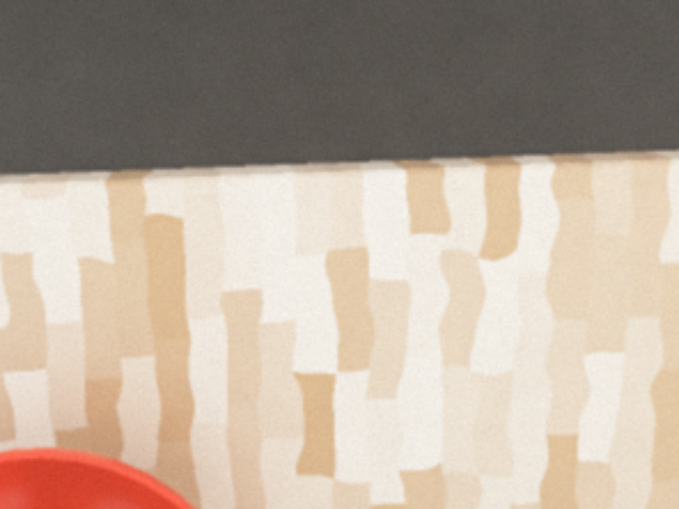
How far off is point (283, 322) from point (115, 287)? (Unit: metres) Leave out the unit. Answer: 0.08
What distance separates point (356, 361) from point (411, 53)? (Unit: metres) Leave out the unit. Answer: 0.628
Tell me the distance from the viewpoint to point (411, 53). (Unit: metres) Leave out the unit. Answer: 1.027
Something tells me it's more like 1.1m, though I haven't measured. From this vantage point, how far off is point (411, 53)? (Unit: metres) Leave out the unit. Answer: 1.027
